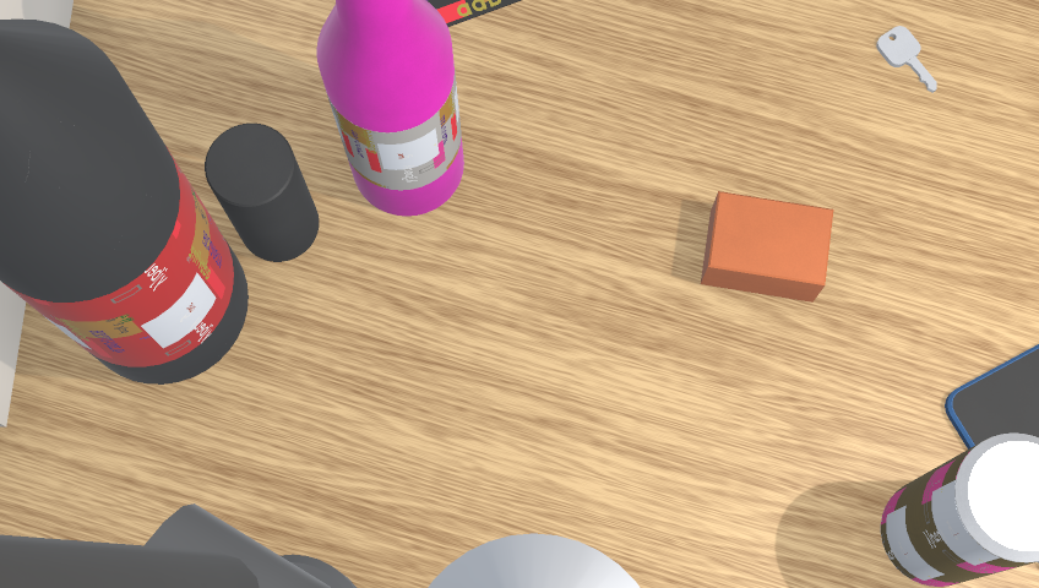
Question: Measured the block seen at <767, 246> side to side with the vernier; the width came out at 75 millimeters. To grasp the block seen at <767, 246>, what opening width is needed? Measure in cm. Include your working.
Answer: Real size = 7.5 cm (your figure)
Answer: 7.5 cm
